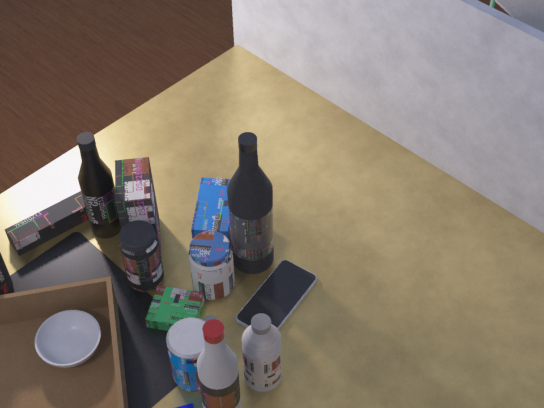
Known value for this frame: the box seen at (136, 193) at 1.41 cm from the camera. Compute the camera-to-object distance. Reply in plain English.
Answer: That 1.41 cm doesn't fit this picture. I'd estimate 1.41 meters.
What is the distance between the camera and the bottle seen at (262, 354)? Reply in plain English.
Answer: Roughly 1.27 meters from the viewpoint.
